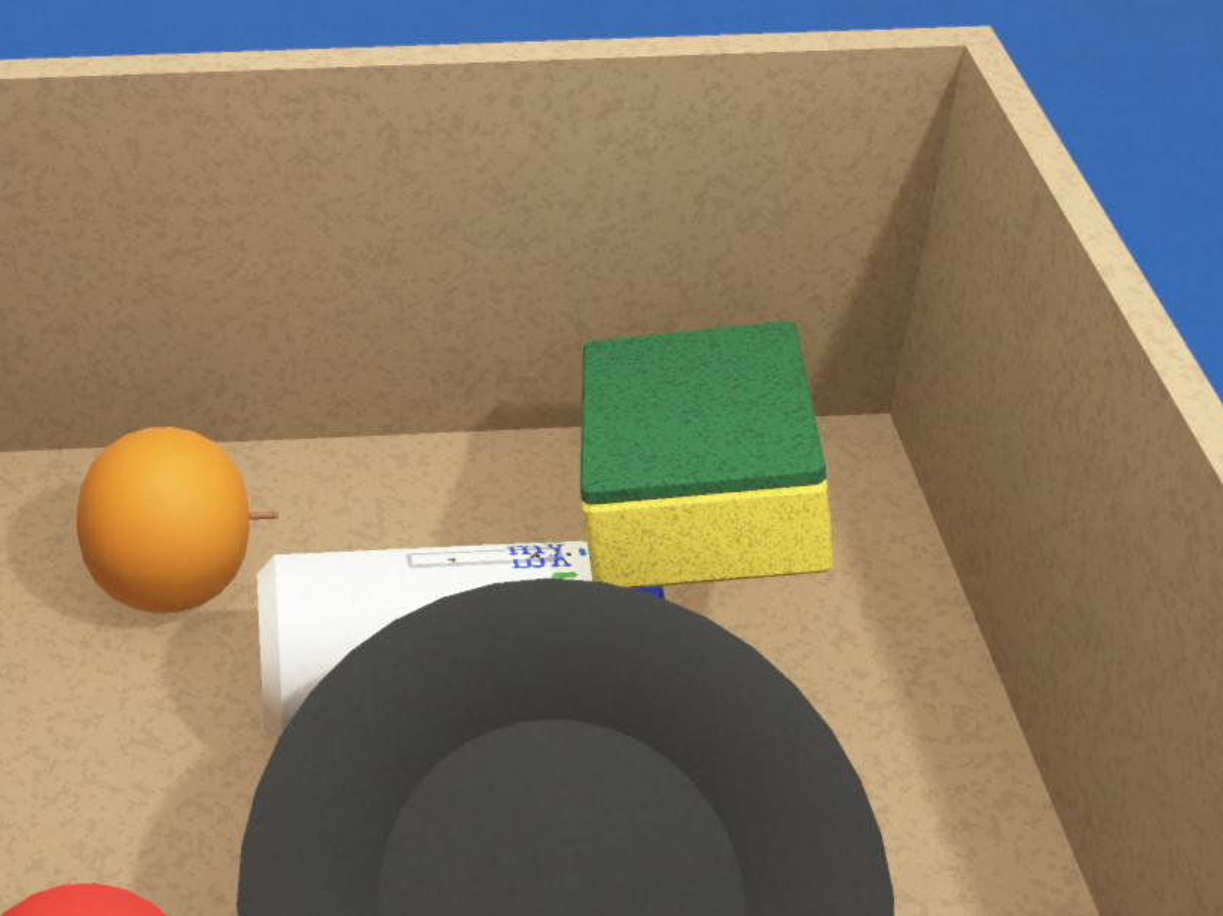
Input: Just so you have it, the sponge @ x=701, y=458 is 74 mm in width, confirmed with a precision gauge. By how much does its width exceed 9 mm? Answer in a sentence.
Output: That would be 65 mm.
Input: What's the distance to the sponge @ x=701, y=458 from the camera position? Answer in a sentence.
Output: The camera sees the sponge @ x=701, y=458 at a depth of 659 mm.
